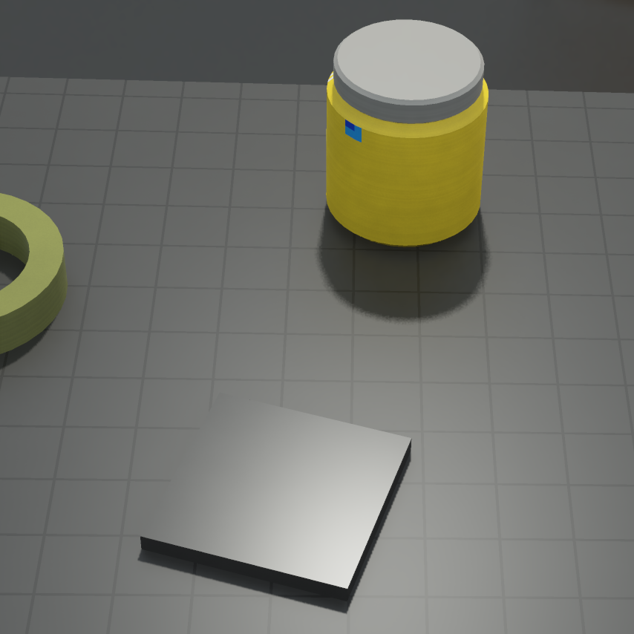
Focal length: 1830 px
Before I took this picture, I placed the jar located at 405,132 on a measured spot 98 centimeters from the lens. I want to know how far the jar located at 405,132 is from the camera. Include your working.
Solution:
Distance from the camera = 98.0 cm (given)
So the depth is 98.0 cm.
